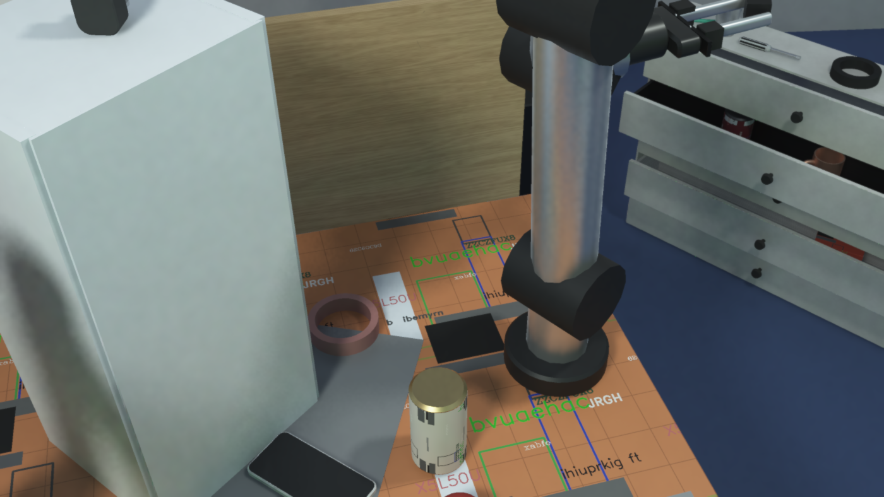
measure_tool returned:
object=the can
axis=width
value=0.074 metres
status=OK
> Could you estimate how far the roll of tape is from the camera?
about 1.422 metres
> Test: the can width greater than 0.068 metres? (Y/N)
Y
